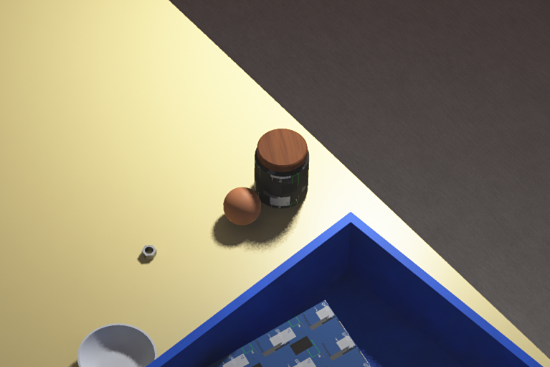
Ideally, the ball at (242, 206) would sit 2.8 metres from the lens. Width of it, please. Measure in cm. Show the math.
Depth ≈ 345.1 cm
Endpoints: (229, 192), (255, 219)
Apparent size = √((255 - 229)² + (219 - 192)²) = 37 px
Focal length ≈ 2330 px
True size = depth · apparent size / focal length = 345.1 · 37 / 2330 = 5.5 cm
